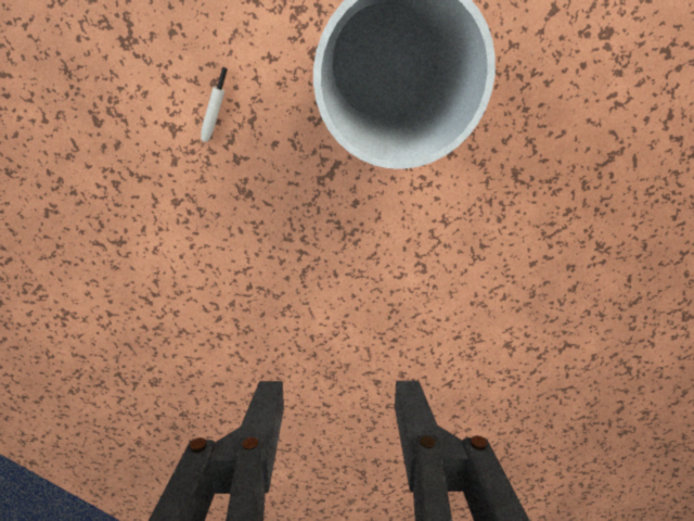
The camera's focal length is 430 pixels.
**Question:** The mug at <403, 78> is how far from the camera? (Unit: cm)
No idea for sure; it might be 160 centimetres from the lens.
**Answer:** 27.5 cm.

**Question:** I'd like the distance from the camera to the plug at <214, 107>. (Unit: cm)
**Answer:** 28.2 cm.

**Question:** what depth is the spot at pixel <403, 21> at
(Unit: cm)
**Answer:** 26 cm.

